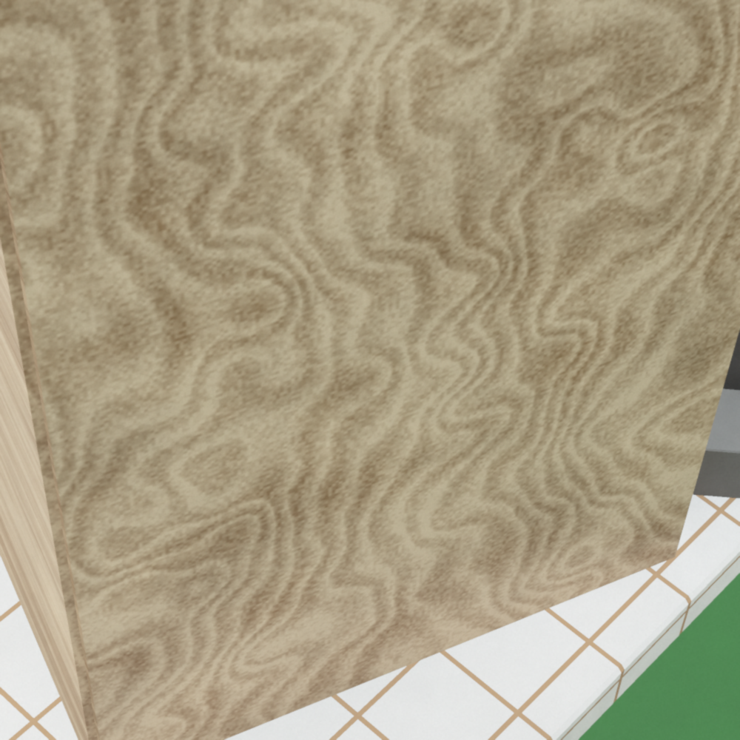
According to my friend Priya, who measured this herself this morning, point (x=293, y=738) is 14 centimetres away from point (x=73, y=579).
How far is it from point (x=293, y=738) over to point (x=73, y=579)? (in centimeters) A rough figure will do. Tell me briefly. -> Going straight from point (x=293, y=738) to point (x=73, y=579) covers 14 centimetres.
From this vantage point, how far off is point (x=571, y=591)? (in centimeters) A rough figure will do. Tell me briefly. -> Seen from the camera, point (x=571, y=591) lies at a depth of 67 centimetres.
